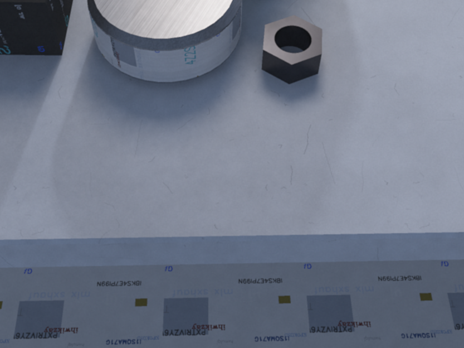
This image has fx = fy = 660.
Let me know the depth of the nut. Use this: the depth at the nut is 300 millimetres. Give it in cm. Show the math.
Distance ~ 30.0 cm (from the question)
No estimate is needed, so the answer is 30.0 cm.
